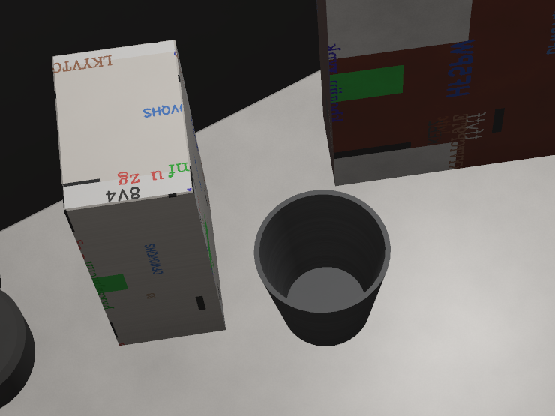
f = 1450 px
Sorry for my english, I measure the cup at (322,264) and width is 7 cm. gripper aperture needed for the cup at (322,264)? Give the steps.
Real size ~ 7.0 cm (your figure)
There's nothing to calculate: the width is 7.0 cm.
